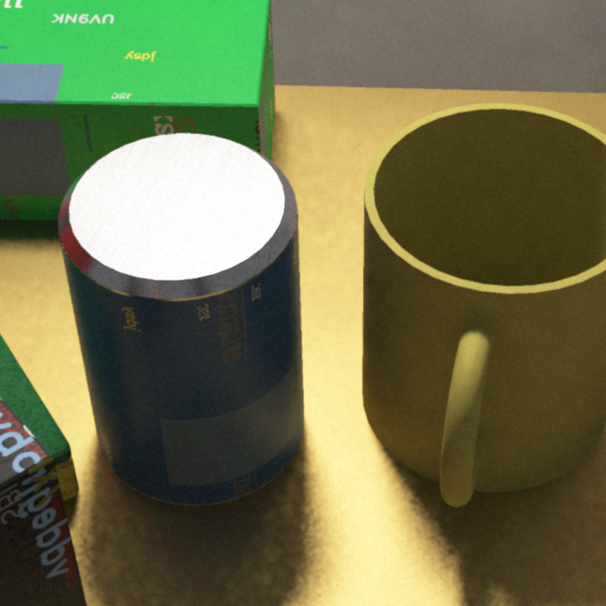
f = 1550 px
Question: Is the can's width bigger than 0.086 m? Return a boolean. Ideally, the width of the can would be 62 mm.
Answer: False

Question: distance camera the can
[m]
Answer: 0.46 m

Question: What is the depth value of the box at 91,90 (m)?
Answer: 0.591 m

